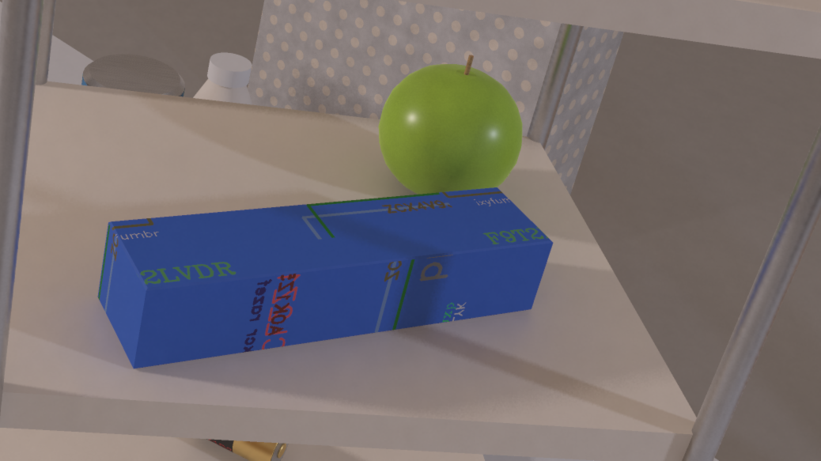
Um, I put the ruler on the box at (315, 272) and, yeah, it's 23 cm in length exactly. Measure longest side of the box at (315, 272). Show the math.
Actual size = 23.0 cm, as given
There's nothing to calculate: the length is 23.0 cm.
